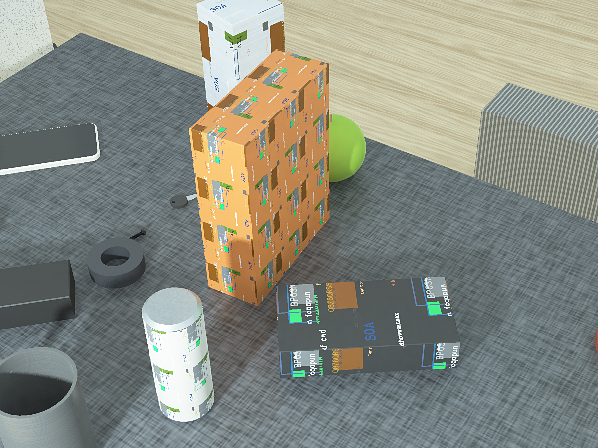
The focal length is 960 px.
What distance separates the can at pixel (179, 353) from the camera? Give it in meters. 0.842 m
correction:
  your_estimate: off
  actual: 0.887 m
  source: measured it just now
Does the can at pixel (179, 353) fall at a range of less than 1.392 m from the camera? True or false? true
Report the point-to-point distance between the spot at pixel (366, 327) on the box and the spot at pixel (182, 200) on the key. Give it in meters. 0.336 m
